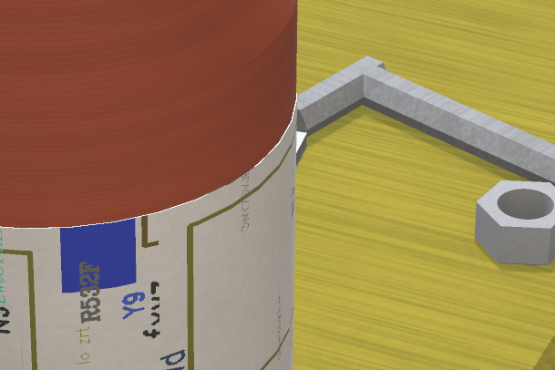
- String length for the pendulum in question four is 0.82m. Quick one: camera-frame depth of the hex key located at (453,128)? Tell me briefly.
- About 0.475m from the camera.
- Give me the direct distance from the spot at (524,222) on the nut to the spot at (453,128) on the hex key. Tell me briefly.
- Just about 0.033m.
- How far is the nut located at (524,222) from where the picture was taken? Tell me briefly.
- Around 0.447m.
